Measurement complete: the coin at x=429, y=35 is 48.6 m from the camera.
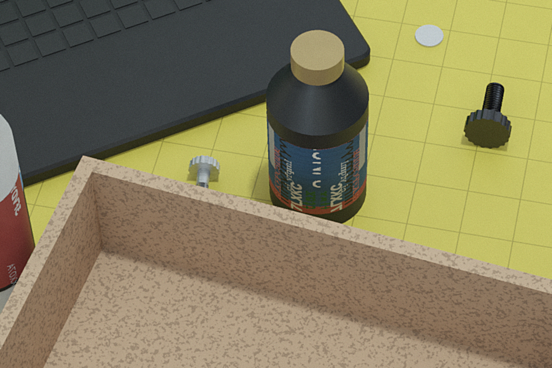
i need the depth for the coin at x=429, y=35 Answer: Roughly 48.6 inches. The 48.6 m figure must have the wrong number or unit.
